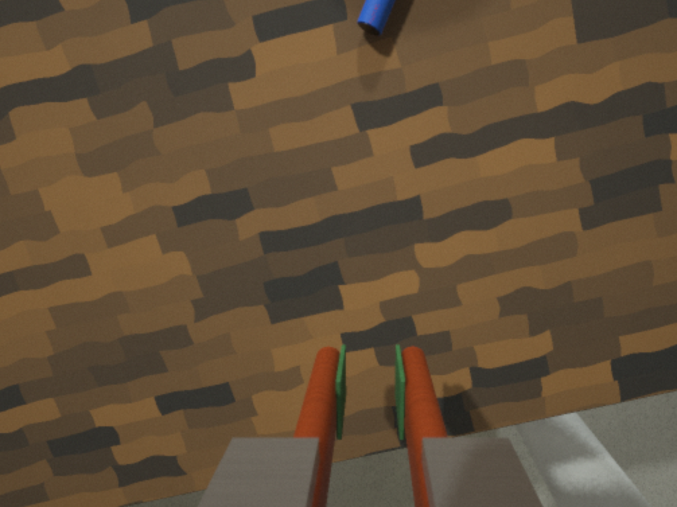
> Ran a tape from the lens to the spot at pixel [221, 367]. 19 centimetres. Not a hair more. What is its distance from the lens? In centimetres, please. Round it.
19
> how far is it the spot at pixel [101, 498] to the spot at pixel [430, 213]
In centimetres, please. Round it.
22
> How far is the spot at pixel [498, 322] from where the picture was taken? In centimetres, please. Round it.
17
